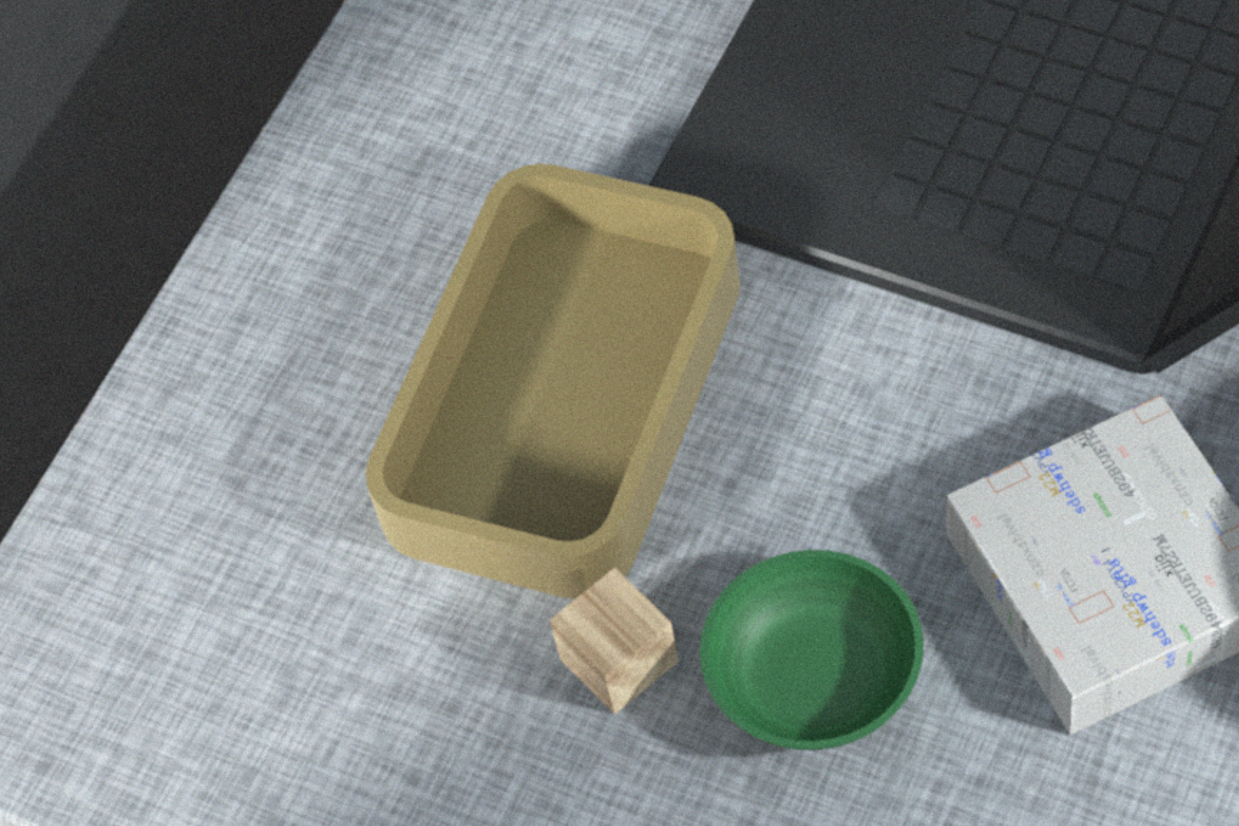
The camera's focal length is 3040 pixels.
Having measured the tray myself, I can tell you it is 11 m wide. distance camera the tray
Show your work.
11 m can't be right, so I'll go by the picture.
Real size ≈ 10.6 cm
Edge pixels: (427, 327), (685, 428)
Size in the image = √((685 - 427)² + (428 - 327)²) = 277 px
Depth = focal length × real size / size in the image = 3040 × 10.6 / 277 = 116.3 cm
